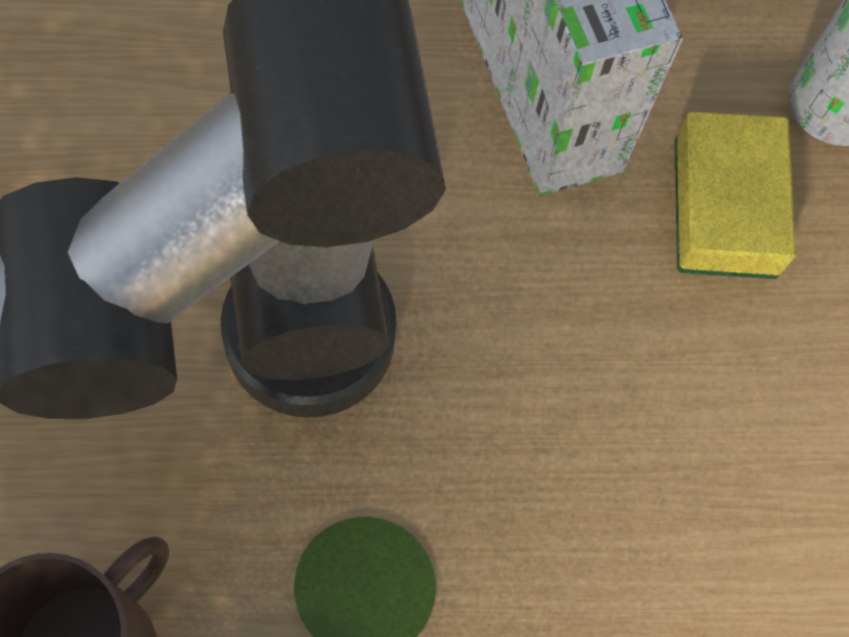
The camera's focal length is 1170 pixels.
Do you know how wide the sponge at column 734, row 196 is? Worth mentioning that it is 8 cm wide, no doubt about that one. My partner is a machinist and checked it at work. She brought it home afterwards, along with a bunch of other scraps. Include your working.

Real size ≈ 8.0 cm (as stated)
Answer: 8.0 cm
